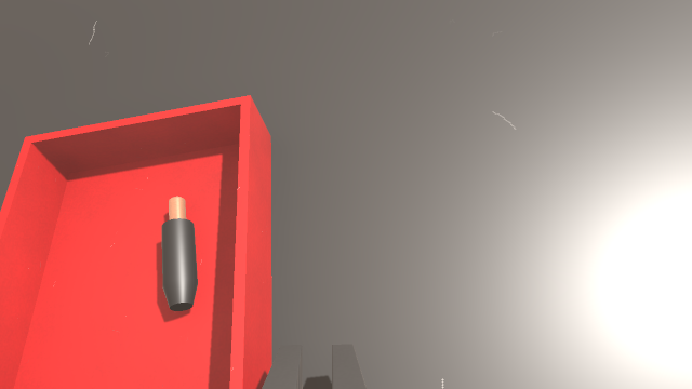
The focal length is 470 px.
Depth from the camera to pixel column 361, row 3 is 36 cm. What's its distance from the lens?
I'll go with the given 36 cm.
